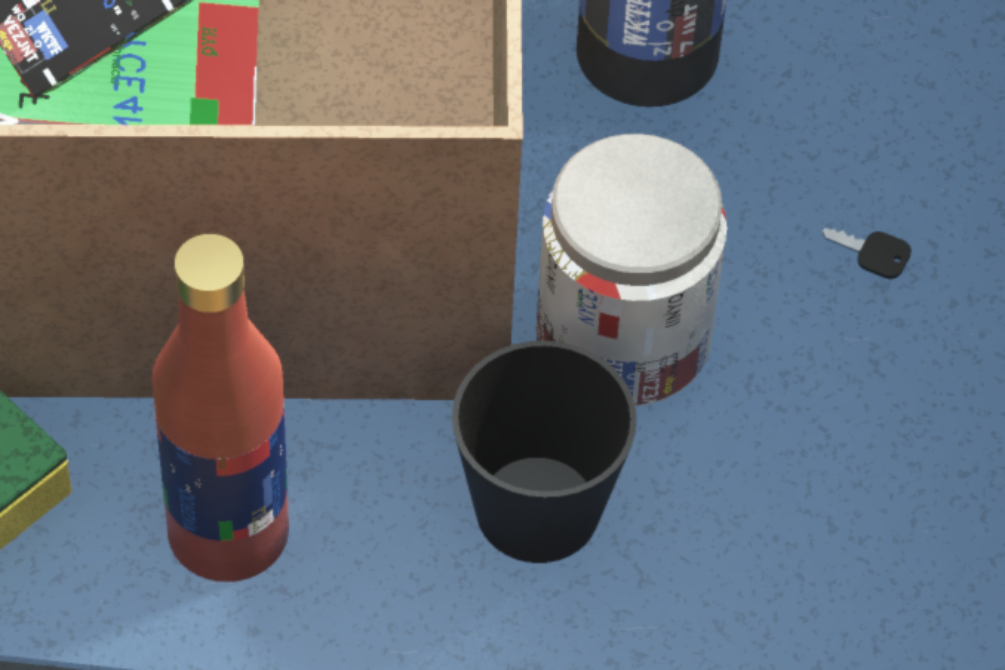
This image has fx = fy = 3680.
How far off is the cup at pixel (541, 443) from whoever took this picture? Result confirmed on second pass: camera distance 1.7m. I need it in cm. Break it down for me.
Depth = 170.0 cm (given)
Answer: 170.0 cm
